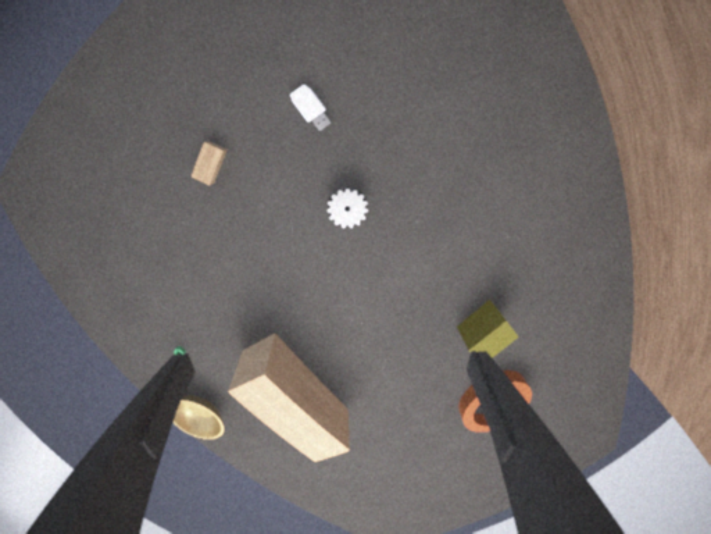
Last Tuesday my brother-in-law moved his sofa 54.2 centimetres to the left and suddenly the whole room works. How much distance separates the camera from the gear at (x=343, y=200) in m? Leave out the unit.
0.265
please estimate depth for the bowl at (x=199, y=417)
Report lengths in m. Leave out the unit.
0.397
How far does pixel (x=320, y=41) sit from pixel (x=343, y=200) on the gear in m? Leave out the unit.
0.143
